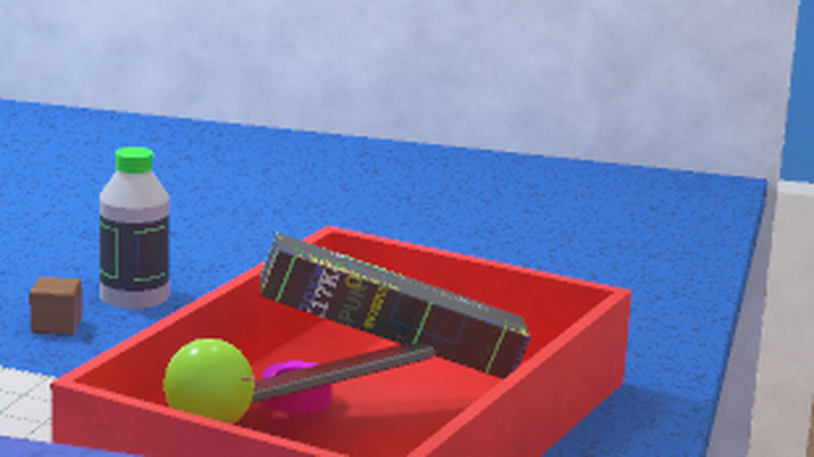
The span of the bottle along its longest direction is 13cm.
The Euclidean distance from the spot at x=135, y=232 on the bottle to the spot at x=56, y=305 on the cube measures 9cm.
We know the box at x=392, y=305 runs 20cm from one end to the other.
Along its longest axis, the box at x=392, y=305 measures 20cm.
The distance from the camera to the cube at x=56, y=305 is 175cm.
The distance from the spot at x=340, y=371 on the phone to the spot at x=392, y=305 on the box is 8cm.
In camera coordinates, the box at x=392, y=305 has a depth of 159cm.
